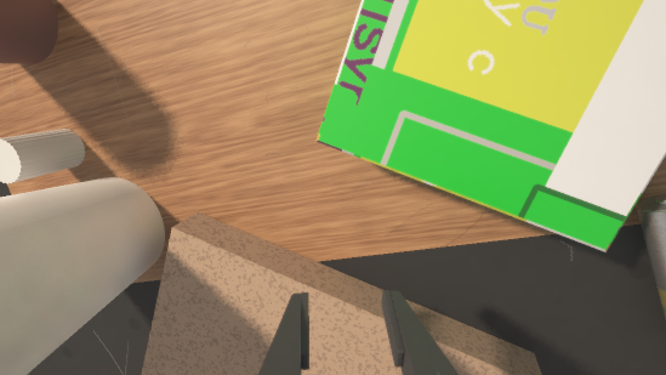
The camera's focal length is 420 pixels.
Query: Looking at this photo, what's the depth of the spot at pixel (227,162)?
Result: approximately 17cm
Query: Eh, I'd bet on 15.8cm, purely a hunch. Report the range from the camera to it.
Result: approximately 17cm
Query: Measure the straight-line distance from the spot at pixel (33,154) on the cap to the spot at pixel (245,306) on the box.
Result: approximately 10.2cm
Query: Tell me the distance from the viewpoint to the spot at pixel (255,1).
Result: approximately 15.1cm
